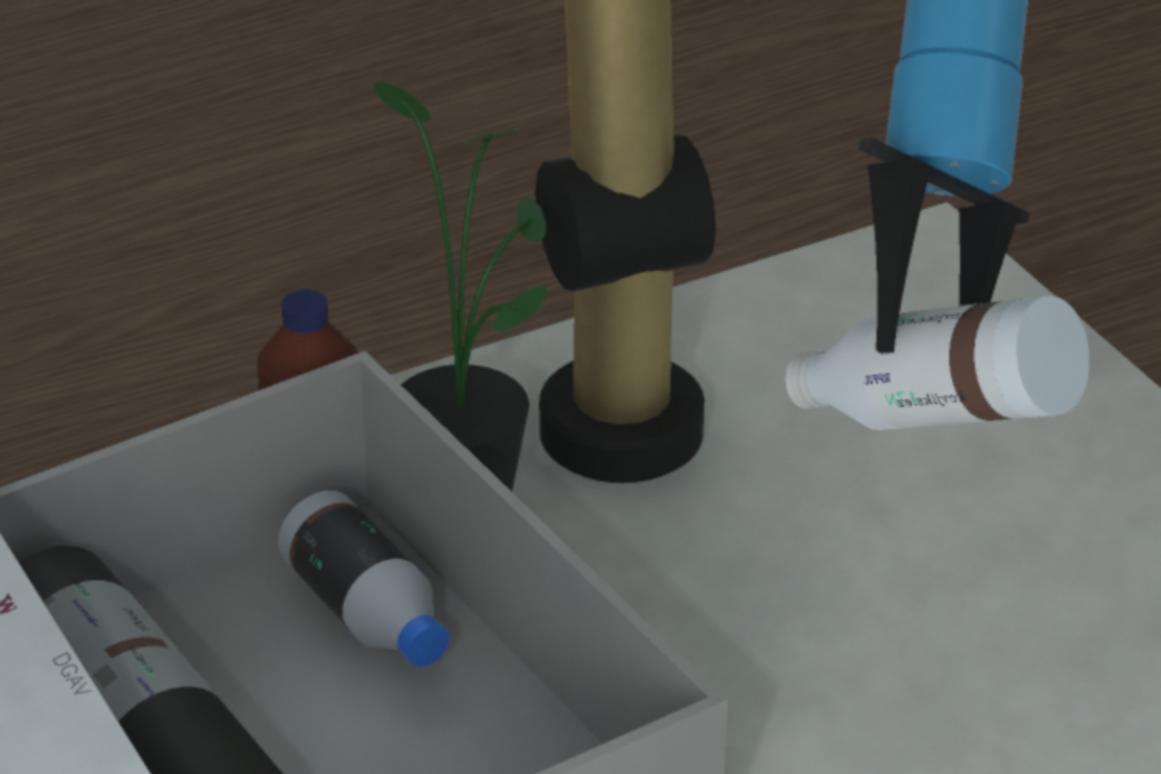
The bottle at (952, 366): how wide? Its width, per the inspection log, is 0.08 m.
0.08 m

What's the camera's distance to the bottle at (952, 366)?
Around 2.22 m

